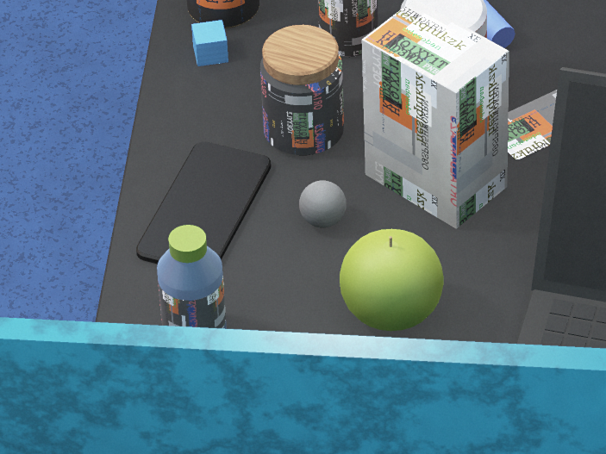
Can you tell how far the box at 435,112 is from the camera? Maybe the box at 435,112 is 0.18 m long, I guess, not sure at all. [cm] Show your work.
Physical size ≈ 17.6 cm
Opposite edges: (433, 214), (436, 11)
Size in pixels = √((436 − 433)² + (214 − 11)²) = 203 px
Focal length ≈ 3200 px
Depth = focal length × physical size / size in pixels = 3200 × 17.6 / 203 = 277.4 cm
